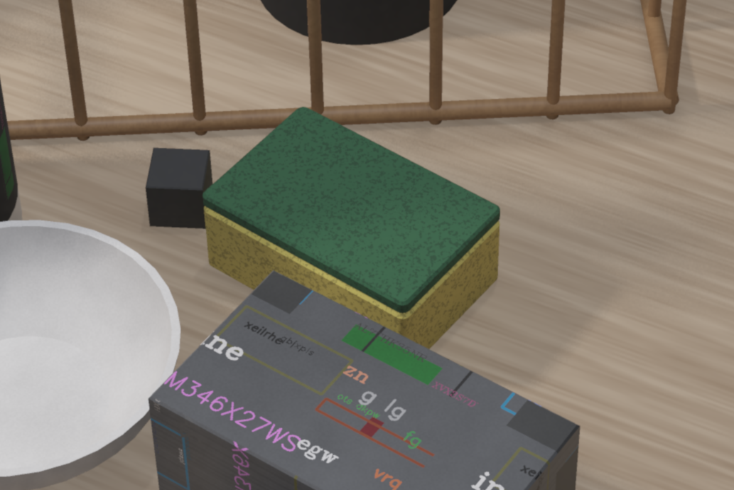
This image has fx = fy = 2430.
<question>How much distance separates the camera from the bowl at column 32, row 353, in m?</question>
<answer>0.873 m</answer>
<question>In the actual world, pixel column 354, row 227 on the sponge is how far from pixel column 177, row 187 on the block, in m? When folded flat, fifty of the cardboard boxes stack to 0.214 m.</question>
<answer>0.078 m</answer>
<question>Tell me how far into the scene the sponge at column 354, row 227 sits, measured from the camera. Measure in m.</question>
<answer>0.867 m</answer>
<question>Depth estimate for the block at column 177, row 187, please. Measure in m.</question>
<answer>0.905 m</answer>
